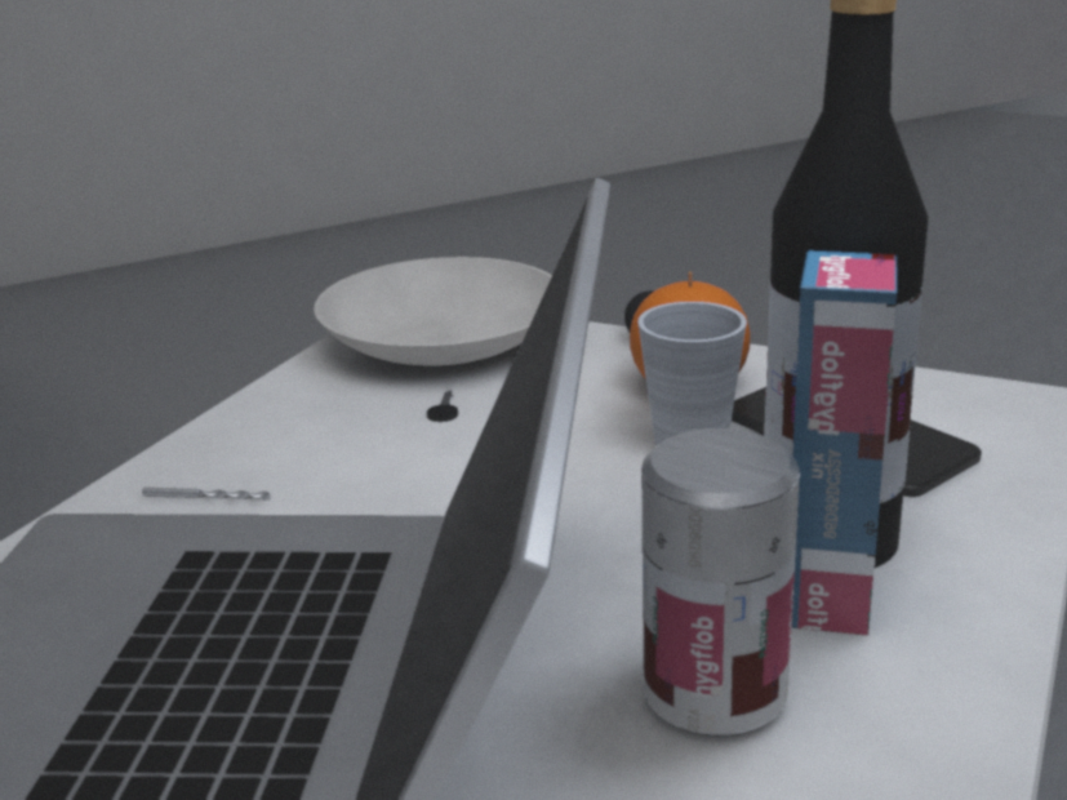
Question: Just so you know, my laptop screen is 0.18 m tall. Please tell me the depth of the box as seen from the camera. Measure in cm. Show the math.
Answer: Real span ≈ 4.0 cm
Edge pixels: (794, 441), (883, 445)
Span in pixels = √((883 − 794)² + (445 − 441)²) = 89 px
Focal length ≈ 1260 px
Depth = focal length × real span ÷ span in pixels = 1260 × 4.0 ÷ 89 = 56.6 cm
